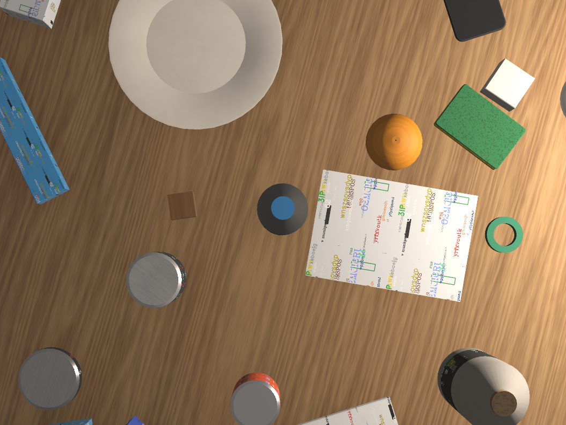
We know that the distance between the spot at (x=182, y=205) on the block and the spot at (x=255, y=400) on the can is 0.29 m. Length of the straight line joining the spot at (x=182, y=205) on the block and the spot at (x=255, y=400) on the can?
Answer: 0.29 m.
